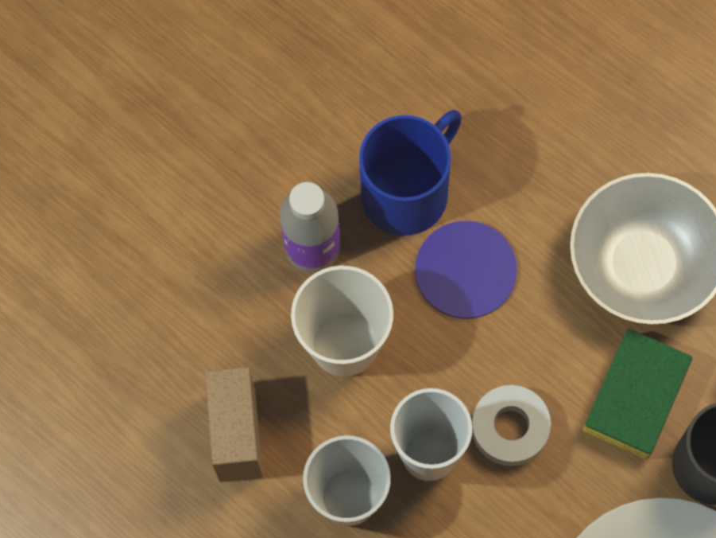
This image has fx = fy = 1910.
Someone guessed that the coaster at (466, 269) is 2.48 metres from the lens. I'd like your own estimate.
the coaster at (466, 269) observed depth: 1.77 metres
